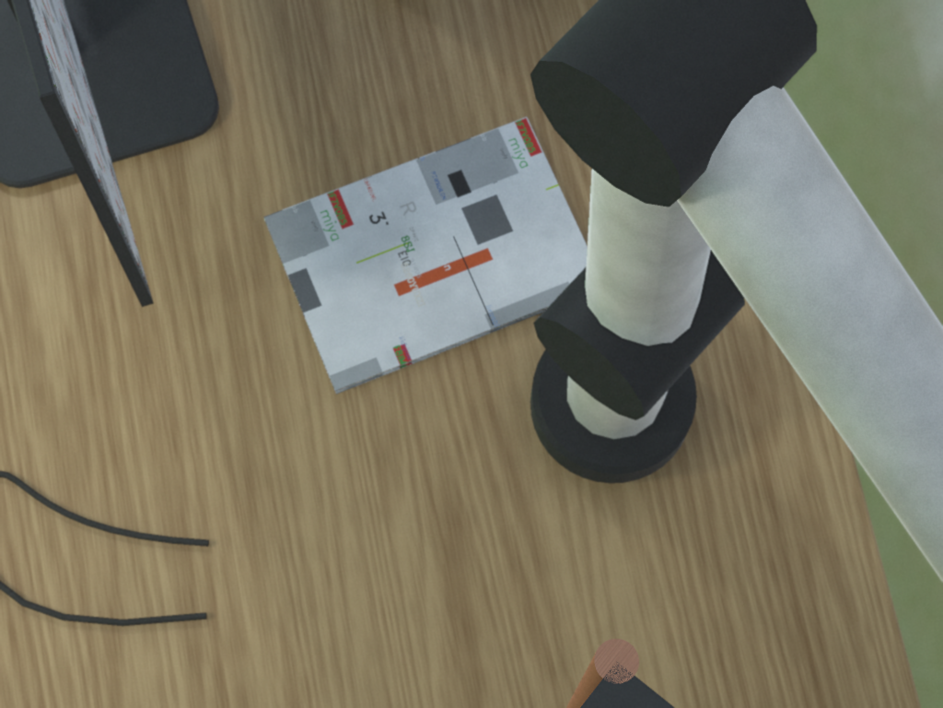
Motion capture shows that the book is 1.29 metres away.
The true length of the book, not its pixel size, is 0.2 metres.
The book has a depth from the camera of 1.29 metres.
